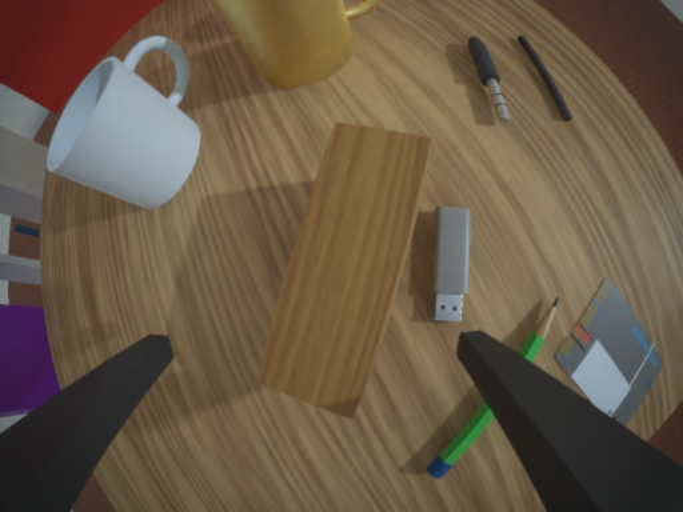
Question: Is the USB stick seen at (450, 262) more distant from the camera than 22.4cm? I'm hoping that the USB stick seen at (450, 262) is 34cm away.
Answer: No

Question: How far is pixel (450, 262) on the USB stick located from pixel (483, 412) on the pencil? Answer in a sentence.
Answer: I get 7.2cm.

